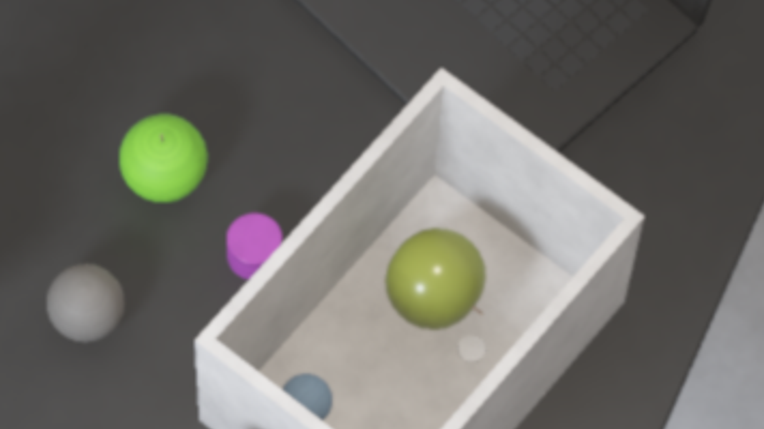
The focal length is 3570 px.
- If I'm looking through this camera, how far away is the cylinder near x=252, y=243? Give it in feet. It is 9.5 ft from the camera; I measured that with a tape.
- 9.5 ft.
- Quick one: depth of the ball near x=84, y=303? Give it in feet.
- Approximately 9.4 ft.
